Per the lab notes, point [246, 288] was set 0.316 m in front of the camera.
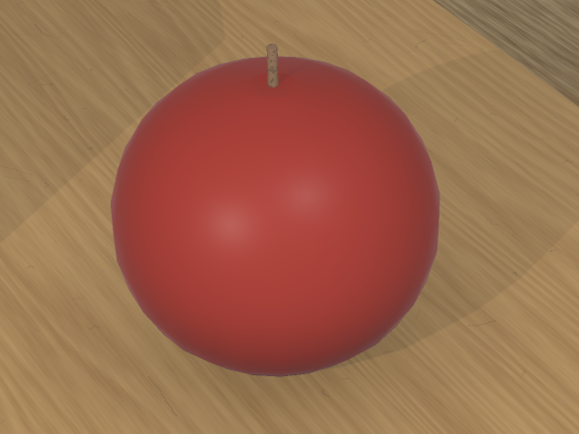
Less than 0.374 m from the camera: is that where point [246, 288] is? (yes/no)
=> Yes.
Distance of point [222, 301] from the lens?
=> Roughly 0.318 m.
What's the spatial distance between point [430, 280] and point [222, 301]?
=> Roughly 0.066 m.
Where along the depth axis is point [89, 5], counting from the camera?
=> Roughly 0.468 m.
